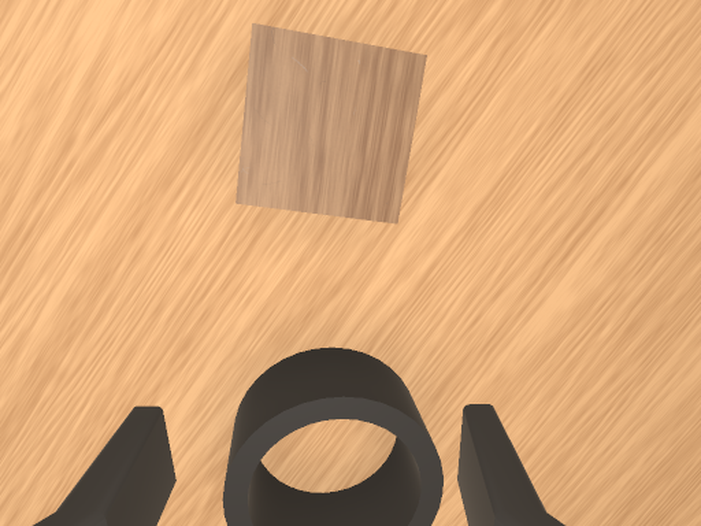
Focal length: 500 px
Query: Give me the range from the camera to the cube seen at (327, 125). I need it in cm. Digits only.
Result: 16.8
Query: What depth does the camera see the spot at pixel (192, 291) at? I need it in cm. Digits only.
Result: 23.6
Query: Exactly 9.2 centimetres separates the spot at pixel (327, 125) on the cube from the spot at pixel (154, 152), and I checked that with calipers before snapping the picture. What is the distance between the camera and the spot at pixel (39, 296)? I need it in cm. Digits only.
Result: 22.8
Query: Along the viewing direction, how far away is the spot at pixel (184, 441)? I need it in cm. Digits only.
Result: 25.6
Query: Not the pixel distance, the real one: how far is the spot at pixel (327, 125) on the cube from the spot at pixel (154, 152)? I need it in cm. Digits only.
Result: 9.2
